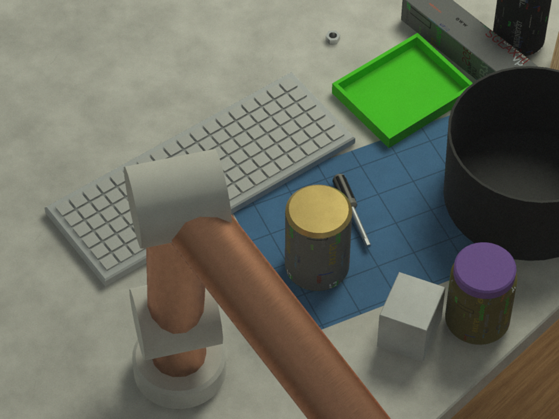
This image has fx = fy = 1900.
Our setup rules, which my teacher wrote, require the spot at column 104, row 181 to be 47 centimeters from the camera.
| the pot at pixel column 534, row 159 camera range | 227 centimeters |
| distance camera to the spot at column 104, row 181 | 223 centimeters |
